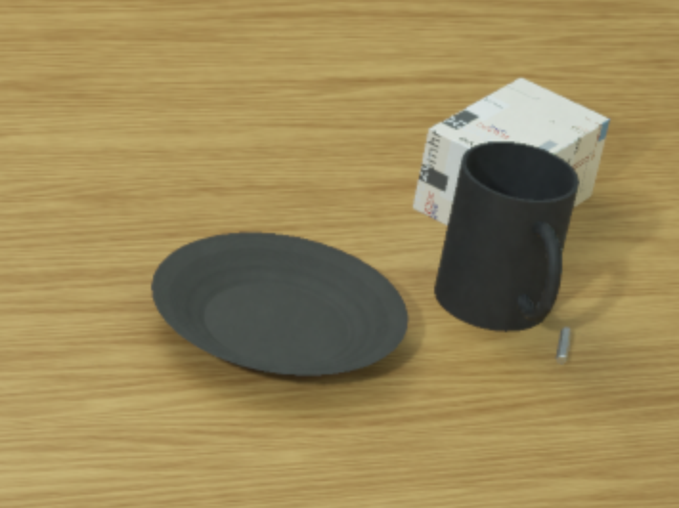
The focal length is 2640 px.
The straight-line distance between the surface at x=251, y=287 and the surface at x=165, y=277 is 0.2ft.
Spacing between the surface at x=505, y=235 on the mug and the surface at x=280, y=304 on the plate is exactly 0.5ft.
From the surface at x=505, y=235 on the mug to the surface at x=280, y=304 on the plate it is 0.5ft.
